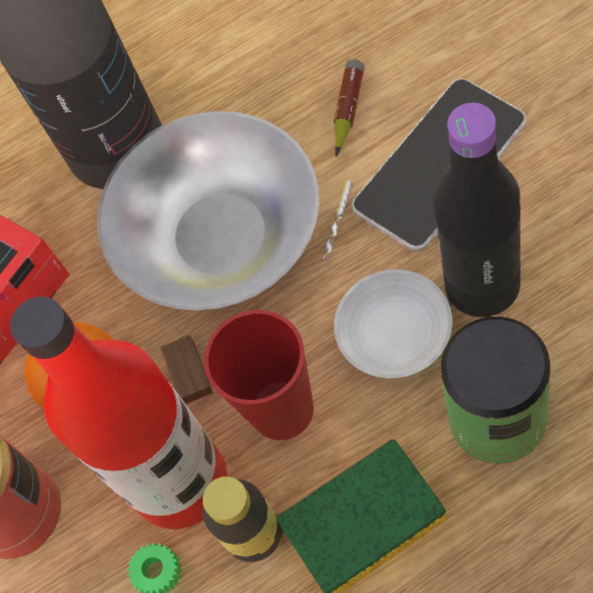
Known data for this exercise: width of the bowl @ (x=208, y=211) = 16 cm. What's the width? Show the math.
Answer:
Actual span ~ 16.0 cm, as given
There's nothing to calculate: the width is 16.0 cm.
